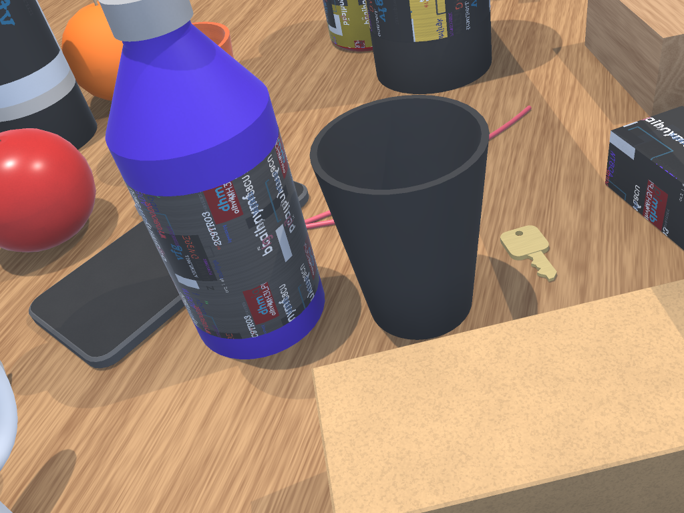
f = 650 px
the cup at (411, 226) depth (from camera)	25 centimeters
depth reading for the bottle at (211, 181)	25 centimeters
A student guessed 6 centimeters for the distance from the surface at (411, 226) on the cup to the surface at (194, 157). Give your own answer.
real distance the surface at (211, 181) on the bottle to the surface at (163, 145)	2 centimeters
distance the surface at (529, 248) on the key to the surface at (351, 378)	15 centimeters
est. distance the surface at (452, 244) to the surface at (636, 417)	10 centimeters
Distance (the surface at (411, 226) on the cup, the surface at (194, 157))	8 centimeters
